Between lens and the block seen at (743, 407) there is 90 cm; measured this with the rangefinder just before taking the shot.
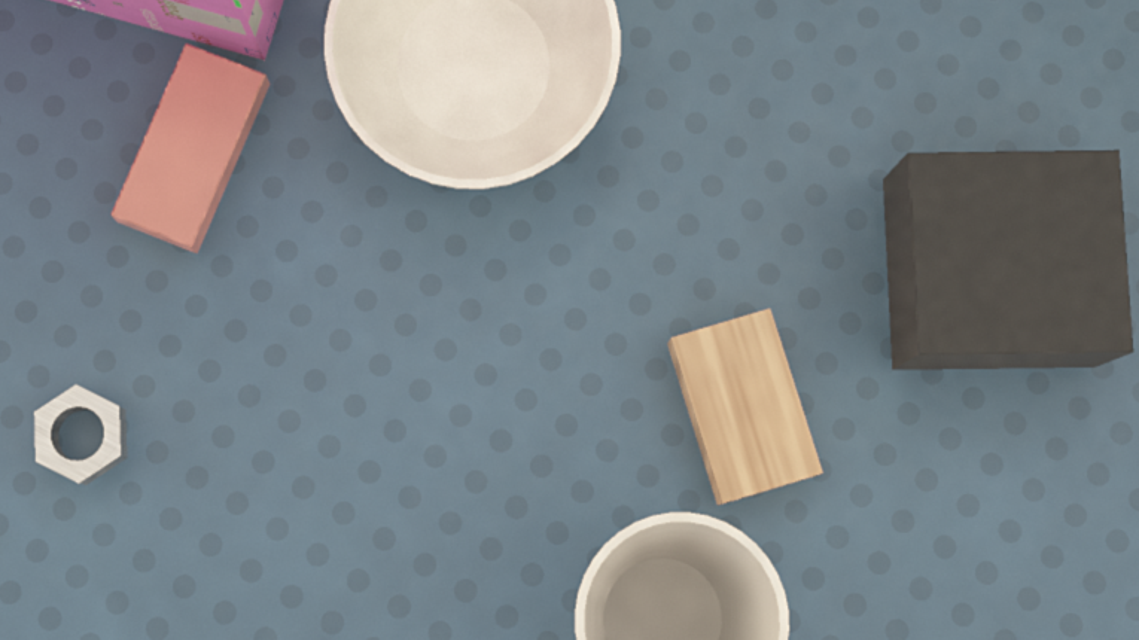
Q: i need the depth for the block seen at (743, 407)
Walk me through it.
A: Depth ≈ 90.0 cm (given)
So the depth is 90.0 cm.
